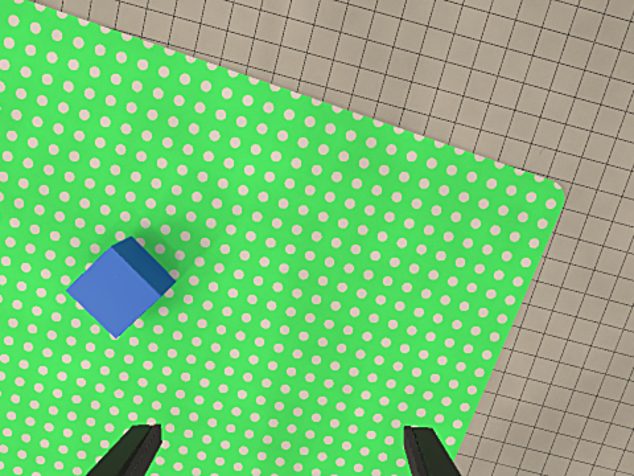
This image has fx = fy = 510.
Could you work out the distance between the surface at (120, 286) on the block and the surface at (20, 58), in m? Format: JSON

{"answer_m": 0.148}

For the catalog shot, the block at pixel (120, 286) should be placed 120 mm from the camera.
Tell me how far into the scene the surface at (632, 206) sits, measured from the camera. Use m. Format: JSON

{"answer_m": 0.317}

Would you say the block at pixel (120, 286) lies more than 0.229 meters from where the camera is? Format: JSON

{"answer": true}

